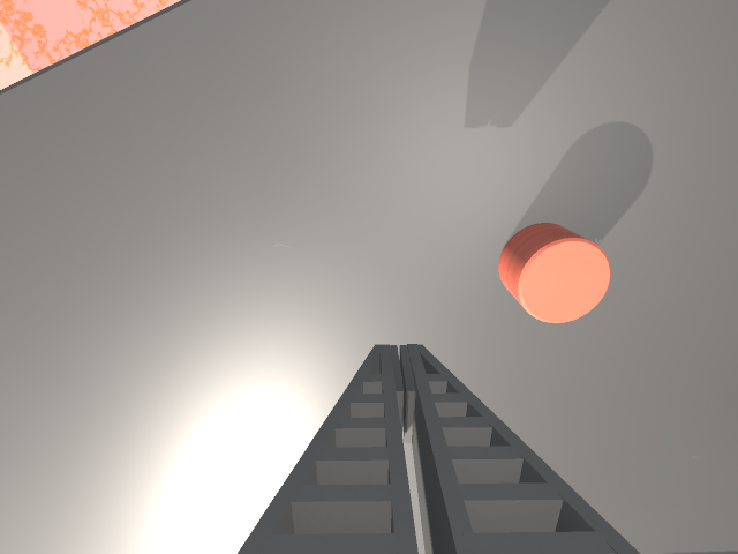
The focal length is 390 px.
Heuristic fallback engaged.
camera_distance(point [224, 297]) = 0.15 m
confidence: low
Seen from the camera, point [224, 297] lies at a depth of 0.17 m.
